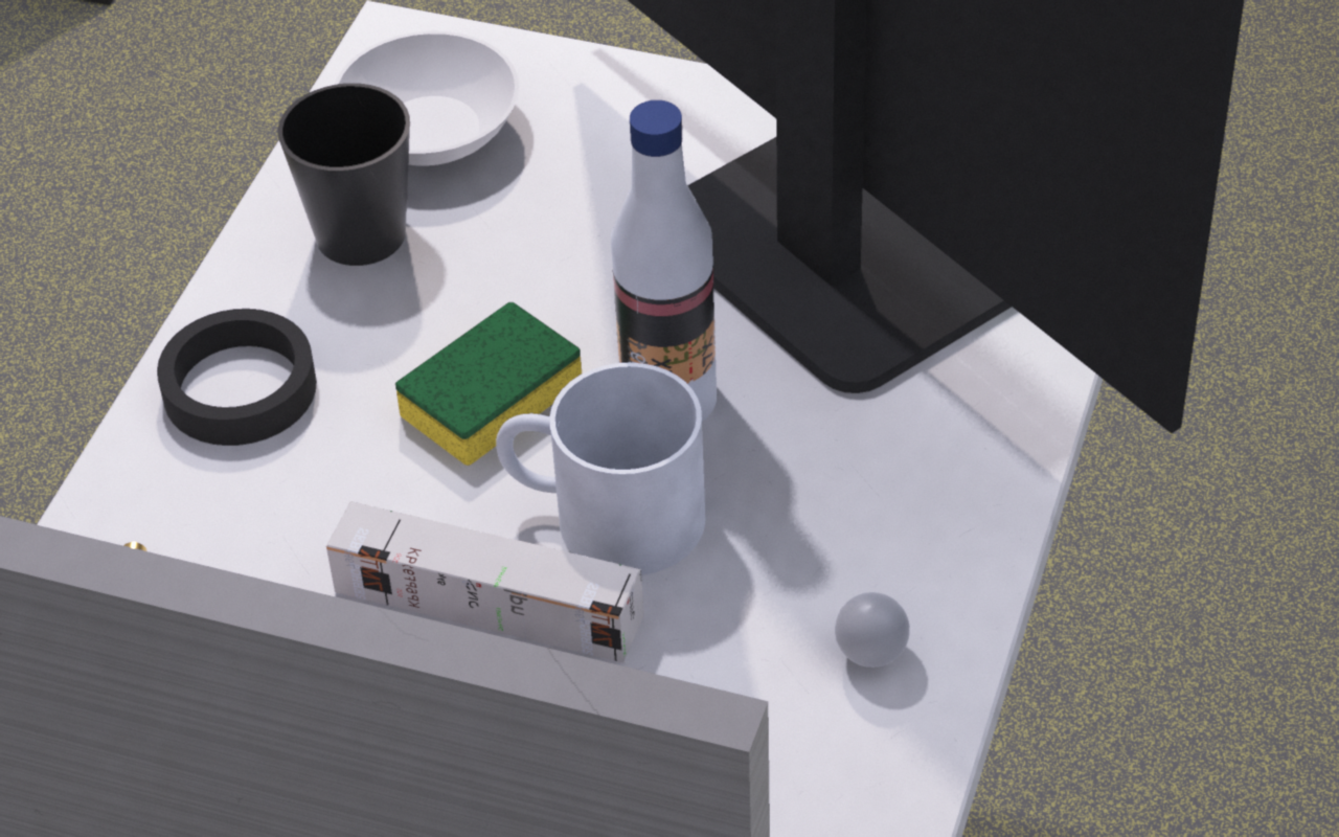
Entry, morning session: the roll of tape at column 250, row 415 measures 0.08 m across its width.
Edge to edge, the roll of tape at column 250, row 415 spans 0.08 m.
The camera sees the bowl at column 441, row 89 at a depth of 1.64 m.
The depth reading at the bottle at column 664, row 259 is 1.37 m.
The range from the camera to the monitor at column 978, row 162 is 1.37 m.
